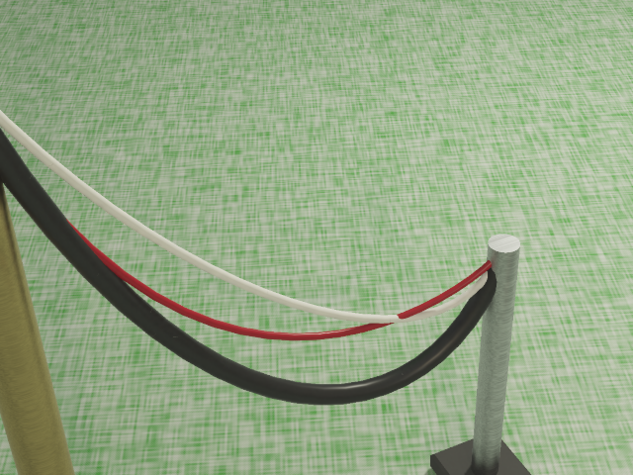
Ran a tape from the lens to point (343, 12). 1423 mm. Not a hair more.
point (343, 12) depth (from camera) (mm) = 1423
